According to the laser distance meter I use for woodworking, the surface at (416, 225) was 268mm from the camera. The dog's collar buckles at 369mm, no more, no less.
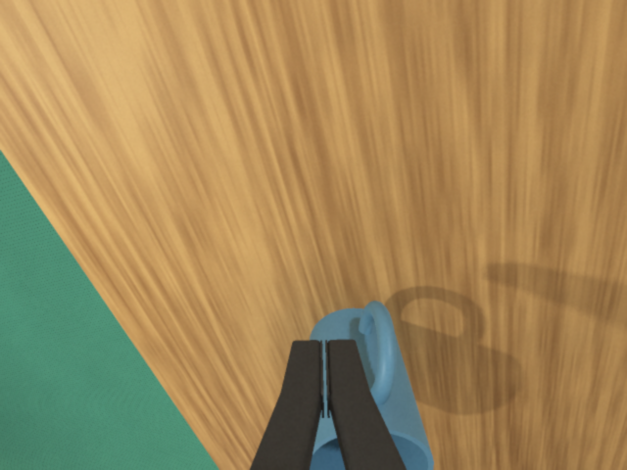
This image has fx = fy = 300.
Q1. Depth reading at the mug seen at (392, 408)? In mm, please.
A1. 214 millimetres

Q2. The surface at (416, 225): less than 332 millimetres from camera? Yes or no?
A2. Yes

